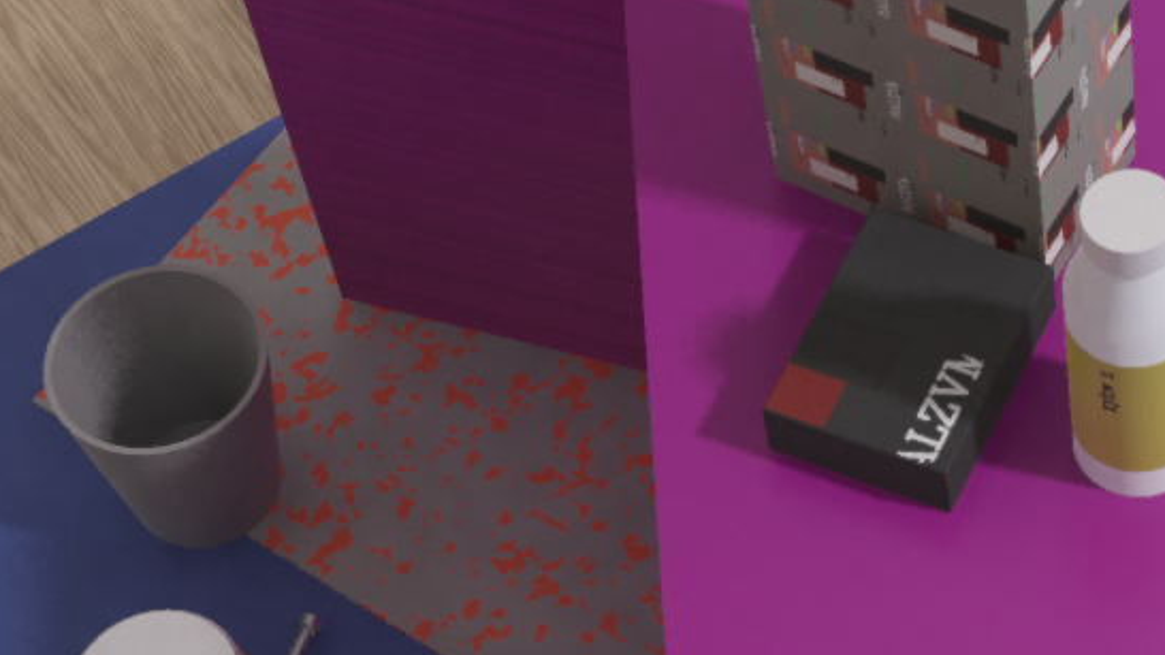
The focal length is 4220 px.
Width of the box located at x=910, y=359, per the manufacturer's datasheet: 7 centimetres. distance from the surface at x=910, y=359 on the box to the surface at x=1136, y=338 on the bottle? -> 11 centimetres
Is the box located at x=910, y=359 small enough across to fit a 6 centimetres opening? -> no
